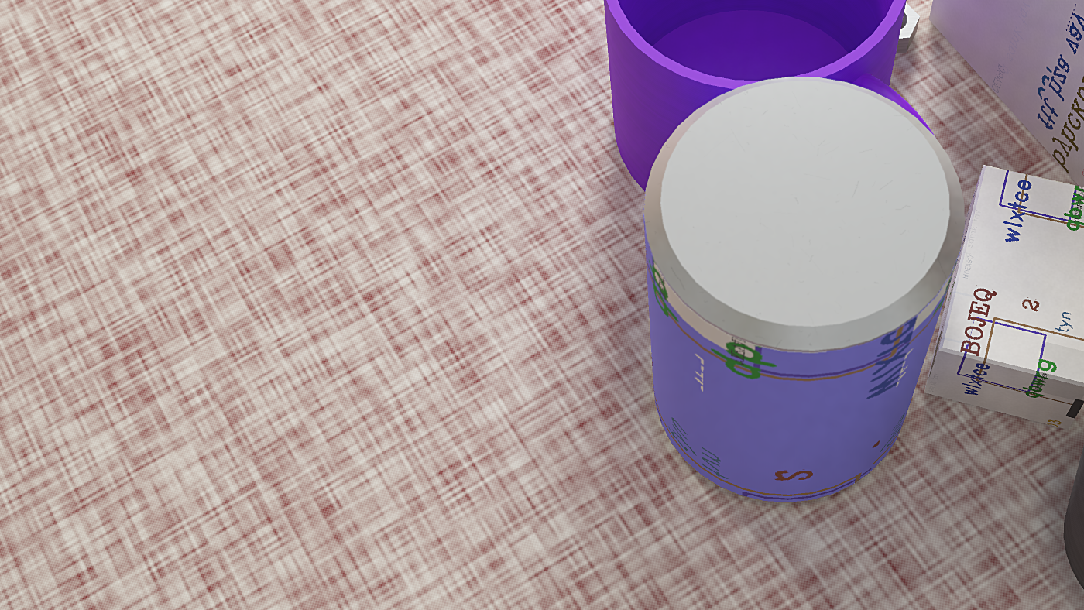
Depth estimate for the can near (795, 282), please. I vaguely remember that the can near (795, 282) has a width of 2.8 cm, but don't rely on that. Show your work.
True size ≈ 7.3 cm
Opposite edges: (645, 240), (932, 335)
Size in pixels = √((932 - 645)² + (335 - 240)²) = 302 px
Focal length ≈ 1490 px
Distance from the camera = focal length × true size / size in pixels = 1490 × 7.3 / 302 = 36.0 cm
